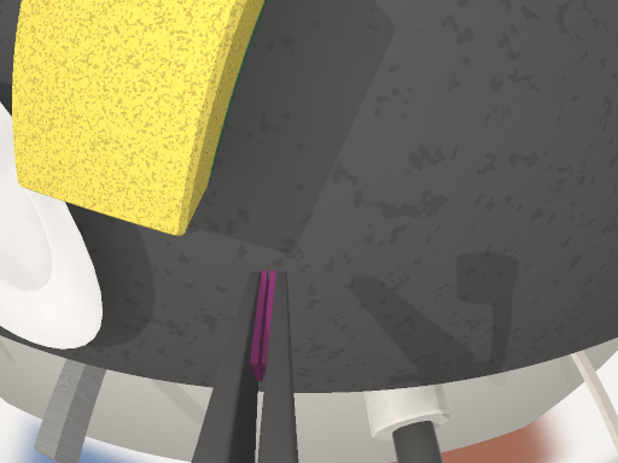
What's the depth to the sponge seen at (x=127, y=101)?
2.4 inches.
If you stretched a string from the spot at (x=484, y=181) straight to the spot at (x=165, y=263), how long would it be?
6.1 inches.
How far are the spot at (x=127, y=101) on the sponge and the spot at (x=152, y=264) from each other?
3.9 inches.
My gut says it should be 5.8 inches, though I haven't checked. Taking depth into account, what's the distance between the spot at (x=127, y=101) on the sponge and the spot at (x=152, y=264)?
3.9 inches.
